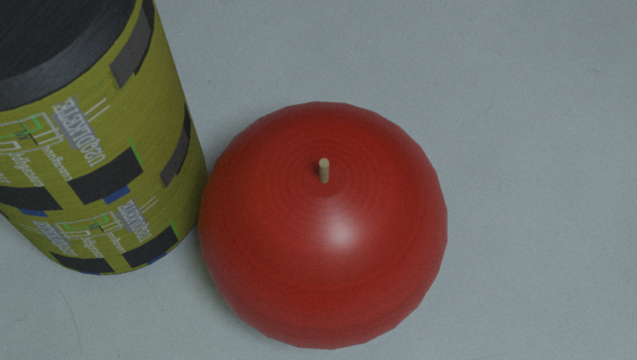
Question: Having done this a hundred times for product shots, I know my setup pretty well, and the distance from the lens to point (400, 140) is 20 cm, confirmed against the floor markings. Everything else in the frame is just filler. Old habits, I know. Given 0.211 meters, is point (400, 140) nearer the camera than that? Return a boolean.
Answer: true

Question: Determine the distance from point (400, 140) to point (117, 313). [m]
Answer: 0.103 meters

